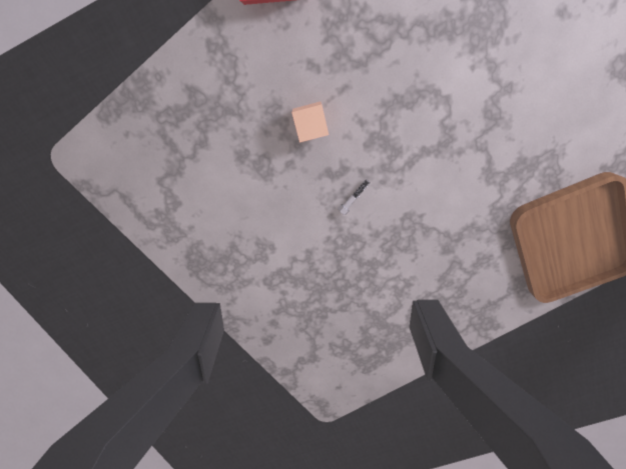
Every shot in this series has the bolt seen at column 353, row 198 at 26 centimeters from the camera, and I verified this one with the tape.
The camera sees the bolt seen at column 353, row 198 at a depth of 26 centimeters.
